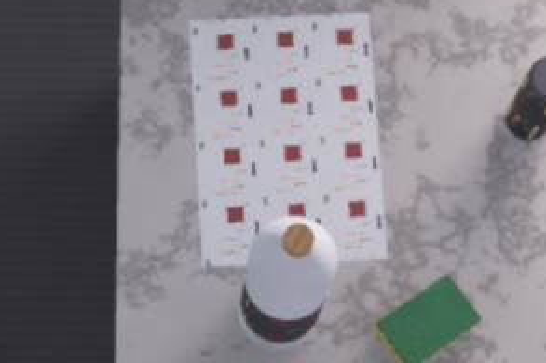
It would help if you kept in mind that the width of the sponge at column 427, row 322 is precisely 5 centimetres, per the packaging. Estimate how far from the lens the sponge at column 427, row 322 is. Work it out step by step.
True size = 5.0 cm (given)
Edge pixels: (410, 298), (445, 347)
Size in the image = sqrt((445 - 410)**2 + (347 - 298)**2) = 60 px
Focal length ~ 1650 px
Depth = focal length * true size / size in the image = 1650 * 5.0 / 60 = 137.5 cm
